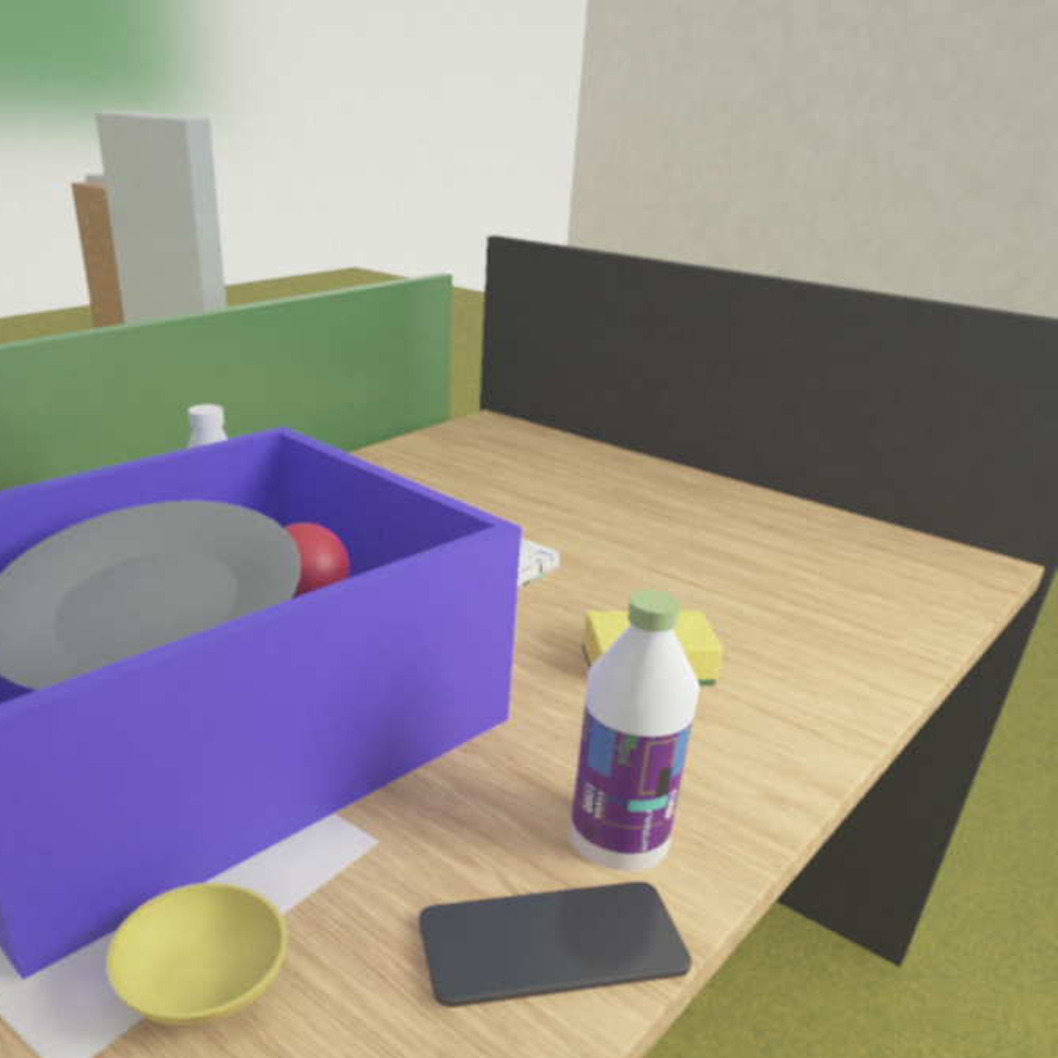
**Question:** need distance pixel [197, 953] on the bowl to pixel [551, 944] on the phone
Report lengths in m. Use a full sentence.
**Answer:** The straight-line distance between pixel [197, 953] on the bowl and pixel [551, 944] on the phone is 0.209 m.

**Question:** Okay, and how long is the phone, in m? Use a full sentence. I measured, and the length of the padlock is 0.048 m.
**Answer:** The overall length of the phone works out to 0.155 m.

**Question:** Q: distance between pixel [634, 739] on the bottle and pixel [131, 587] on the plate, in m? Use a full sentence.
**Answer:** A string stretched from pixel [634, 739] on the bottle to pixel [131, 587] on the plate would measure 0.375 m.

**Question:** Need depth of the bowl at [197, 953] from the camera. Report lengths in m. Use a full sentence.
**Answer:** The range from the camera to the bowl at [197, 953] is 0.565 m.

